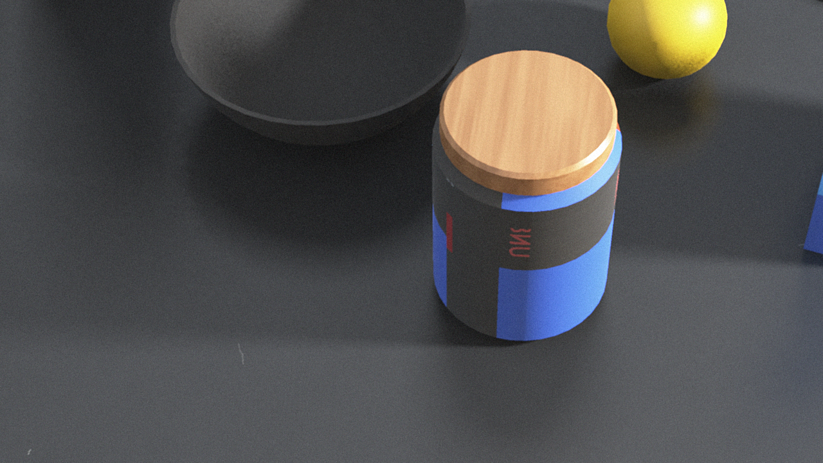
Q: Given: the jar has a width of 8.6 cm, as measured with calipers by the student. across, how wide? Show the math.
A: Real size ≈ 8.6 cm (from the question)
So the width is 8.6 cm.
